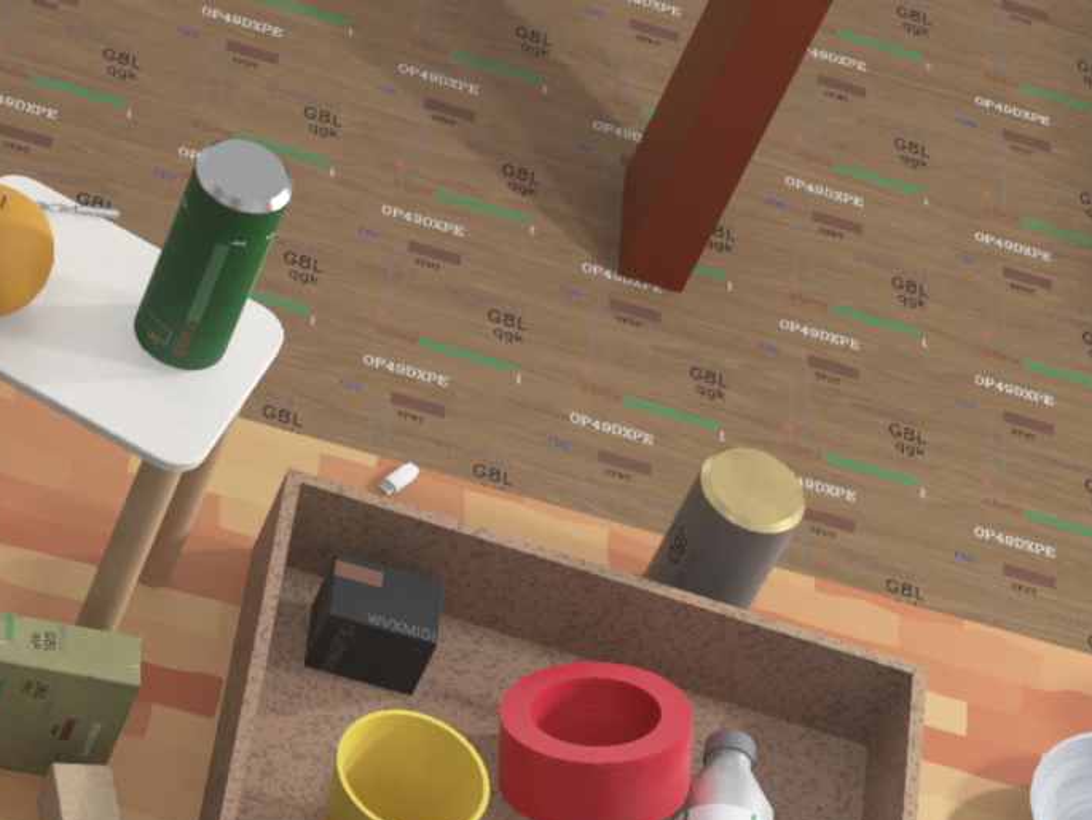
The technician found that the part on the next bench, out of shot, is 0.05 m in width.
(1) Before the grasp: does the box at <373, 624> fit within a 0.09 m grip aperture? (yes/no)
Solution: yes
